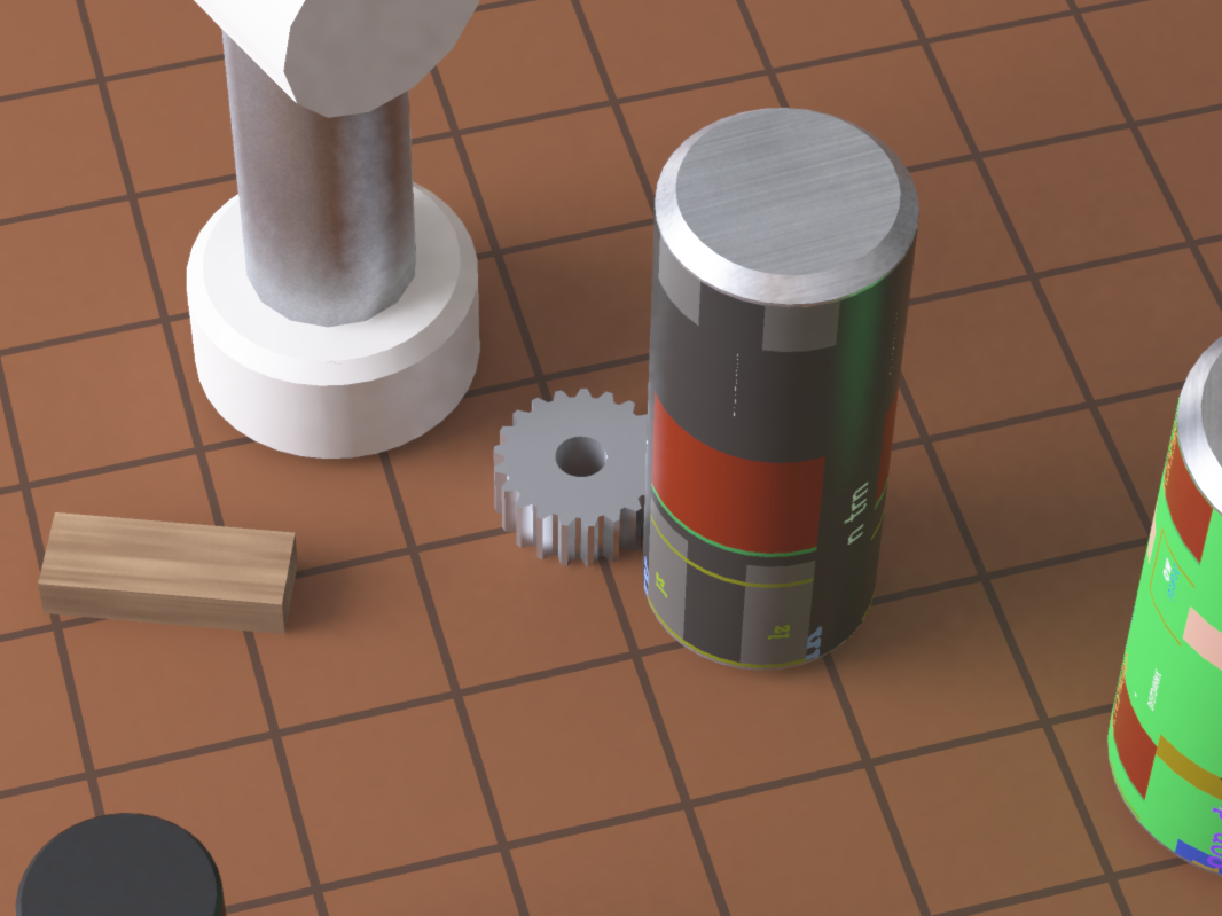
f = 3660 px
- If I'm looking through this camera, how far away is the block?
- 82.4 cm.
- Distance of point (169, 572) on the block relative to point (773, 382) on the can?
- 16.3 cm.
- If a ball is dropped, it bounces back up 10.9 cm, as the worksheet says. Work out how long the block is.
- 5.7 cm.
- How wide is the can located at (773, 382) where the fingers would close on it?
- 5.2 cm.
